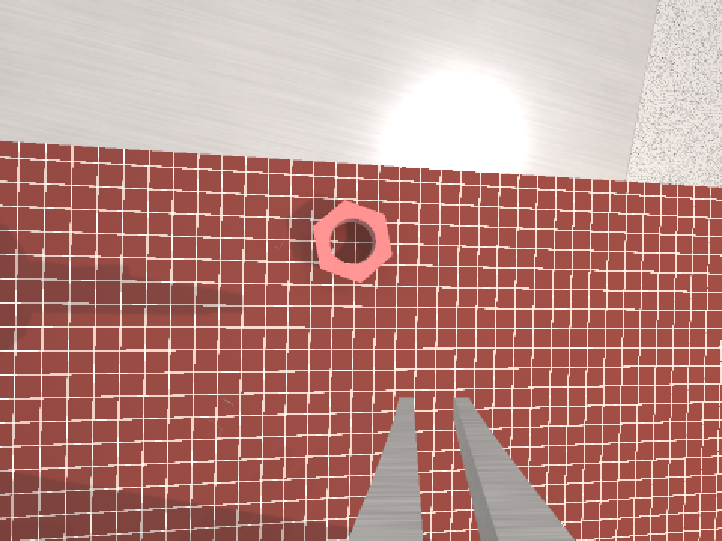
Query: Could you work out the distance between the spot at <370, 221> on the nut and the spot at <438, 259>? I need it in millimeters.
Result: 51 mm.
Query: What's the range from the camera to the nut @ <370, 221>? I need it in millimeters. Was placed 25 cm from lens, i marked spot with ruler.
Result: 250 mm.
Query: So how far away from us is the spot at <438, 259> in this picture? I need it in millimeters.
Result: 275 mm.
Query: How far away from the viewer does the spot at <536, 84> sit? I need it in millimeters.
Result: 278 mm.
